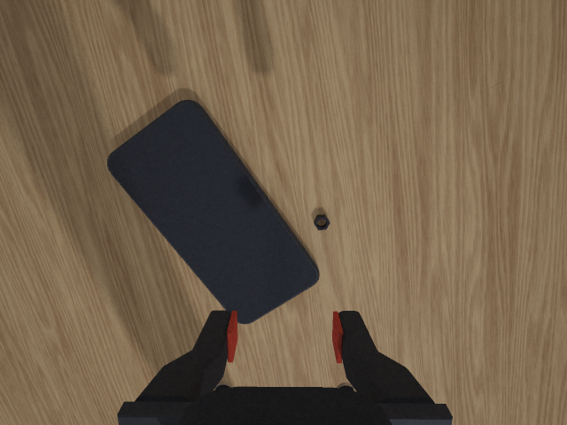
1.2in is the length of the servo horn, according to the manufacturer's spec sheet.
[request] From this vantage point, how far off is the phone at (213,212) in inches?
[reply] about 10.1in
